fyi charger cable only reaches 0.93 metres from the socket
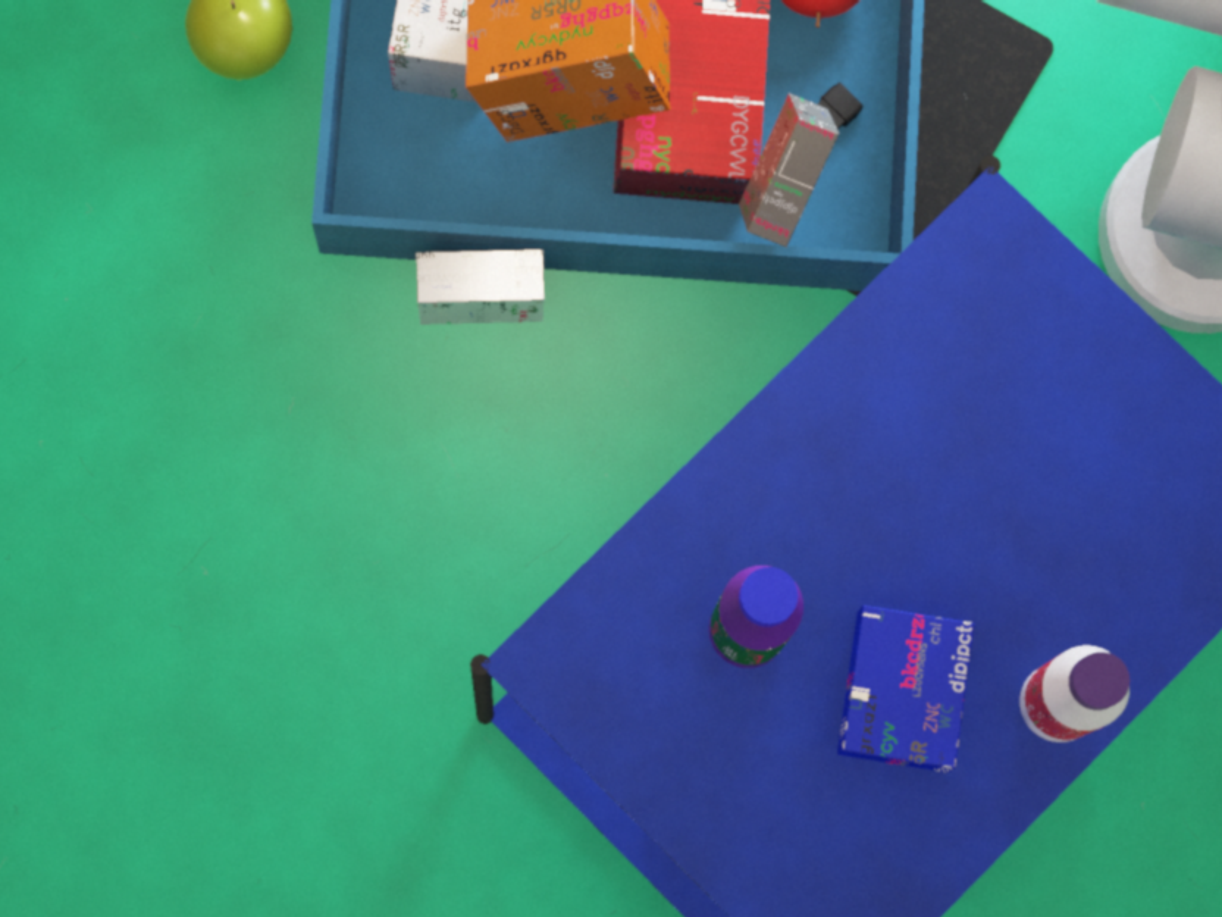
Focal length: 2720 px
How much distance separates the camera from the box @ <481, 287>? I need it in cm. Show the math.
Actual span ≈ 5.0 cm
Edge pixels: (479, 252), (481, 323)
Span in pixels = √((481 - 479)² + (323 - 252)²) = 71 px
Depth = focal length · actual span / span in pixels = 2720 · 5.0 / 71 = 191.5 cm
